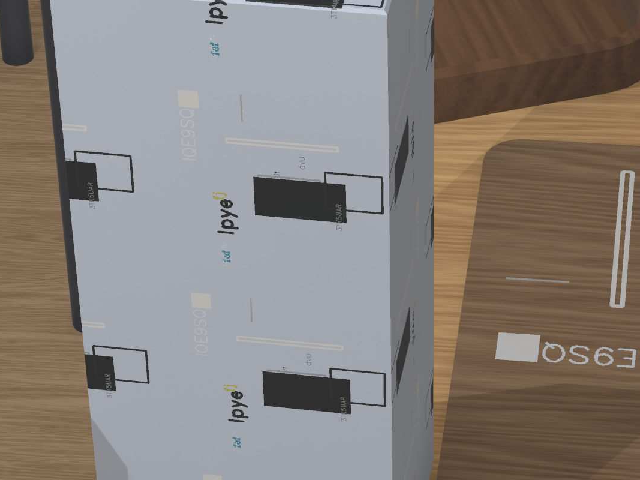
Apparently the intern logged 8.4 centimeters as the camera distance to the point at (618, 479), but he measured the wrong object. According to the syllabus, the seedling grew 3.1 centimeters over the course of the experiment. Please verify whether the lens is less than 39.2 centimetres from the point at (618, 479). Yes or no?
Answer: no
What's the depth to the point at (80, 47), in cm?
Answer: 63.6 centimetres
